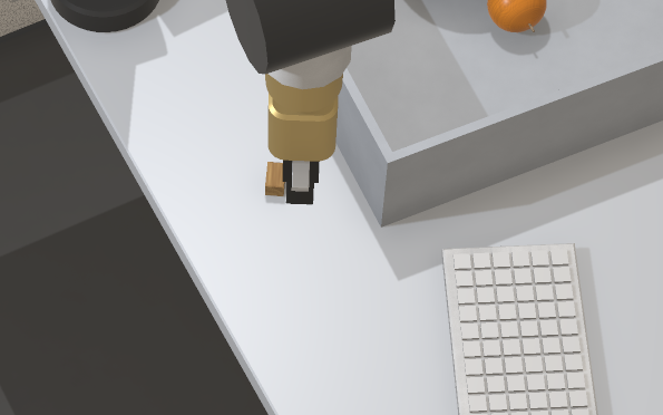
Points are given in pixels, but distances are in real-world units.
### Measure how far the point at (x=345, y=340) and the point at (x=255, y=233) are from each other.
0.15 m

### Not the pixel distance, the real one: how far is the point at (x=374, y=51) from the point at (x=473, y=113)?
0.12 m

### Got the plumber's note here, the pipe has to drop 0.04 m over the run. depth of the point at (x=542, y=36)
2.43 m

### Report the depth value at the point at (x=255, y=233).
2.3 m

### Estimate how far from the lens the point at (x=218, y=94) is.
2.38 m

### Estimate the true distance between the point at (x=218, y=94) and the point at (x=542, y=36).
0.34 m

